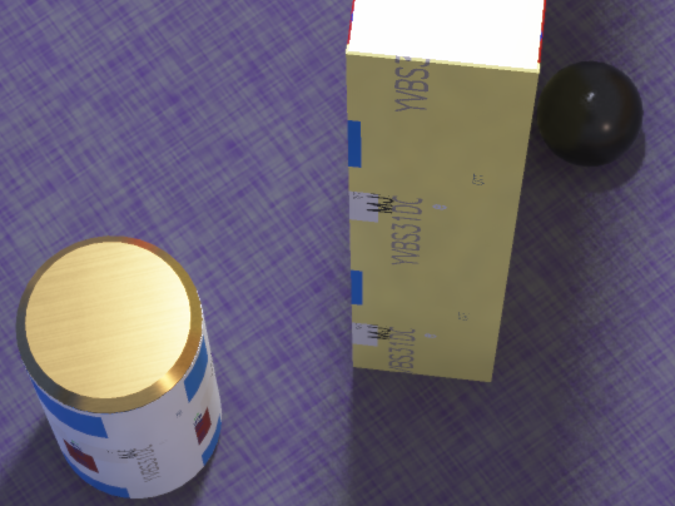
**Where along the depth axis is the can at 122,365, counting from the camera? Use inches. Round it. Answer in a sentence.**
The distance from the camera to the can at 122,365 is 32 in.

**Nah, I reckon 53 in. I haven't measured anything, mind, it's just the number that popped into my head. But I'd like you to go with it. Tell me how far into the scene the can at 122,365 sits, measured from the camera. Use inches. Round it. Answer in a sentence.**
The distance from the camera to the can at 122,365 is 32 in.

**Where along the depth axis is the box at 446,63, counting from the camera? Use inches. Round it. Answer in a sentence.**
The box at 446,63 is at a depth of 26 in.

